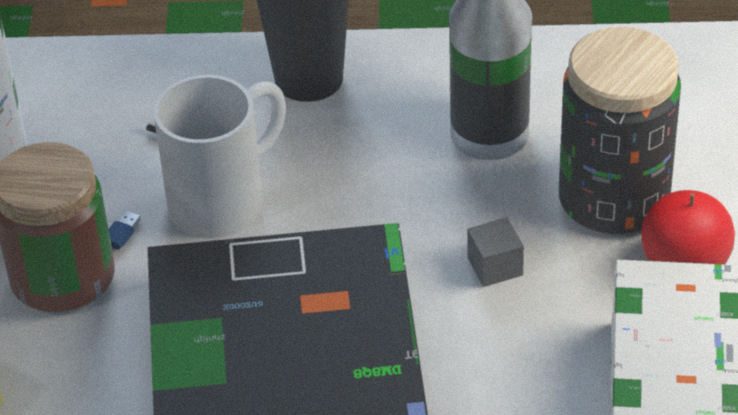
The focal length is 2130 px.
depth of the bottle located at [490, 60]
About 1.45 m

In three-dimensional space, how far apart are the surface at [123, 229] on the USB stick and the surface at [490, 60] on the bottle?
About 0.28 m

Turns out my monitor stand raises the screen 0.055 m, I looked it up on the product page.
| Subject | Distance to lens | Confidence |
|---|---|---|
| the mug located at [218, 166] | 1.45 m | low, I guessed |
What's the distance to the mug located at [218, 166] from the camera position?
About 1.42 m

